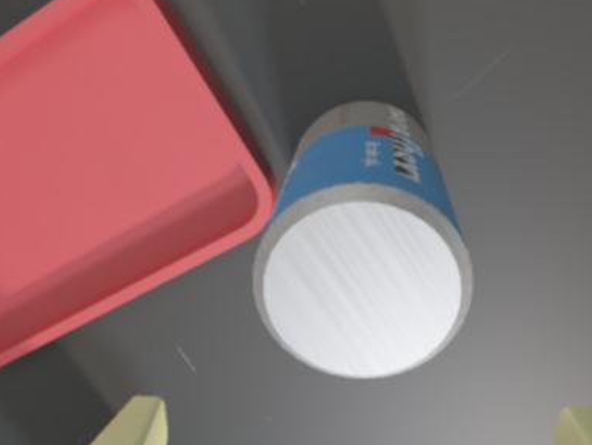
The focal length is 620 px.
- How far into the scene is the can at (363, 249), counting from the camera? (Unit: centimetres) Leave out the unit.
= 17.6
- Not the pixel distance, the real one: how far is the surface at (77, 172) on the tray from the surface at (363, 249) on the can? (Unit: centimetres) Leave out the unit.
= 18.5
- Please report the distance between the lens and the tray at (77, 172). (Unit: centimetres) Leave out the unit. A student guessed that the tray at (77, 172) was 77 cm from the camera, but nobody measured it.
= 30.8
